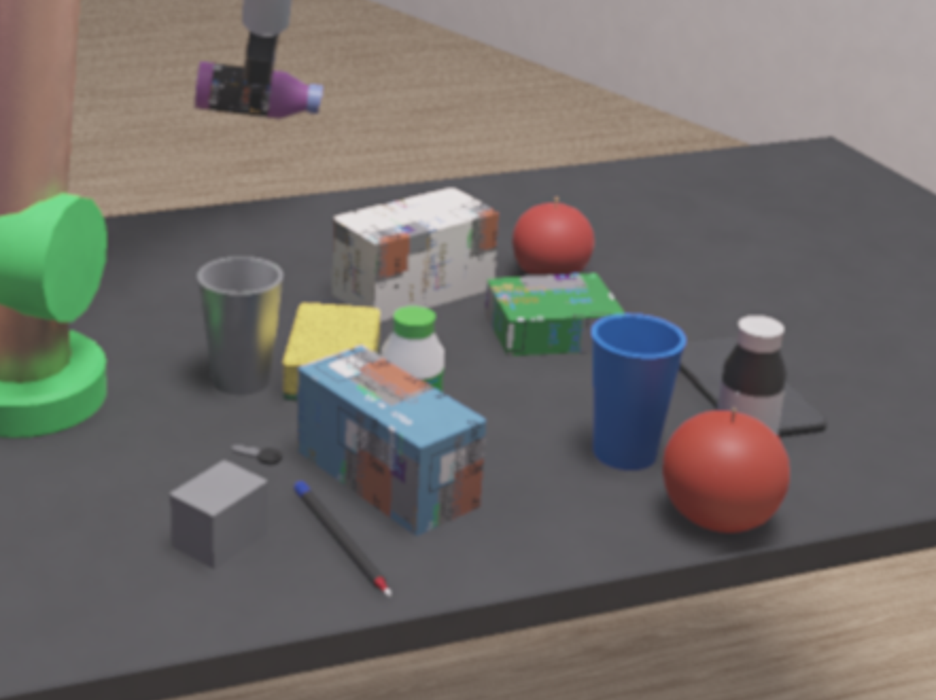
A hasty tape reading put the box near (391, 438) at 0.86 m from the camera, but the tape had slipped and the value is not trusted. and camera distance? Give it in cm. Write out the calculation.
Physical span ≈ 16.0 cm
Opposite edges: (297, 368), (480, 499)
Span in pixels = √((480 - 297)² + (499 - 368)²) = 225 px
Focal length ≈ 1520 px
Depth = focal length × physical span / span in pixels = 1520 × 16.0 / 225 = 108.1 cm
